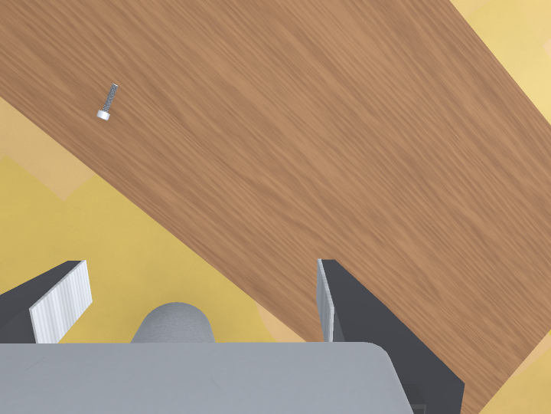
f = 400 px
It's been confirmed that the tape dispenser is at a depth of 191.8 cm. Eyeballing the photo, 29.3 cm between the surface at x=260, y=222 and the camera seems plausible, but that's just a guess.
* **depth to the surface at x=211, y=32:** 23.3 cm
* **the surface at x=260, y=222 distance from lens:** 25.5 cm
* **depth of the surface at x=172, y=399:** 5.4 cm
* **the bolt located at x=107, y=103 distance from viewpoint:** 22.4 cm
